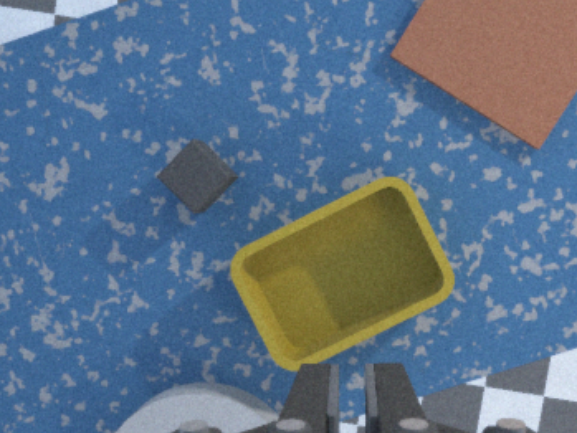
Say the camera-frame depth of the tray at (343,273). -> 43cm.
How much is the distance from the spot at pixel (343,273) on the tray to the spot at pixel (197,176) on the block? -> 9.9cm.
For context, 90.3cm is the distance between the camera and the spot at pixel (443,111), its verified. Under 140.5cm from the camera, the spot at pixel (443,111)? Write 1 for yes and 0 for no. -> 1
